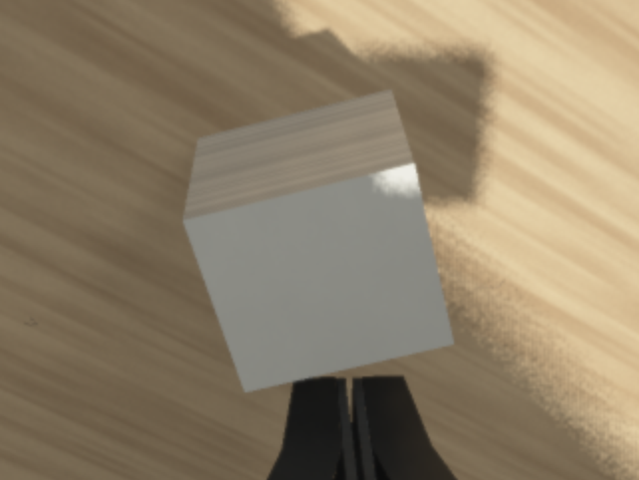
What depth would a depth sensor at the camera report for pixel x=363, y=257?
5.2 in

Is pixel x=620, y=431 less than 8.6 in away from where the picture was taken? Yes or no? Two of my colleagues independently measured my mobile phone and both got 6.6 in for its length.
yes

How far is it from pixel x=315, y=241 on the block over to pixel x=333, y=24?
1.4 in

